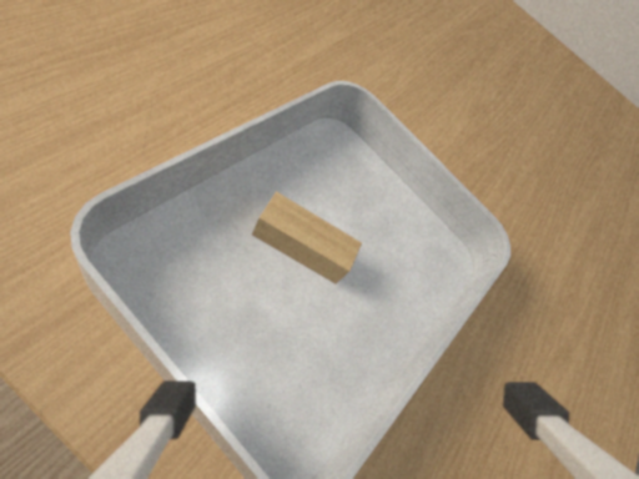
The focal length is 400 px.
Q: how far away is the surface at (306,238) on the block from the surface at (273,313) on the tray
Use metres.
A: Roughly 0.055 m.
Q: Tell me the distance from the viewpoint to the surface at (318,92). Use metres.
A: Roughly 0.324 m.
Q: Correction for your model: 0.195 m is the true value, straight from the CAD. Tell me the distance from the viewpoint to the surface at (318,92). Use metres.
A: 0.195 m.
